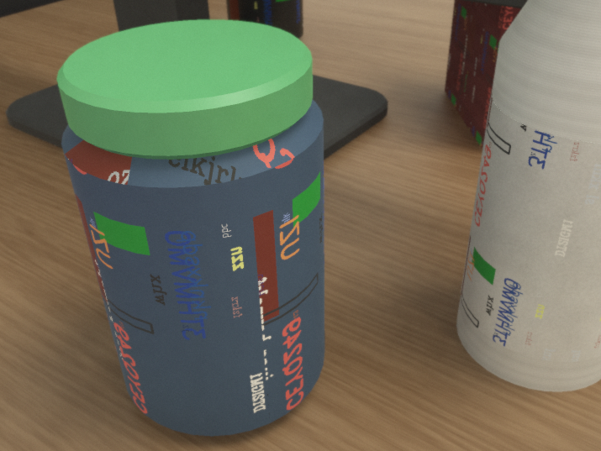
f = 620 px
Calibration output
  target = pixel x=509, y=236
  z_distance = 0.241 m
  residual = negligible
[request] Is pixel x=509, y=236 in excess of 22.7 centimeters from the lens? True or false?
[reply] True.
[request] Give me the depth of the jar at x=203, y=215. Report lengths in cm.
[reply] 18.8 centimeters.
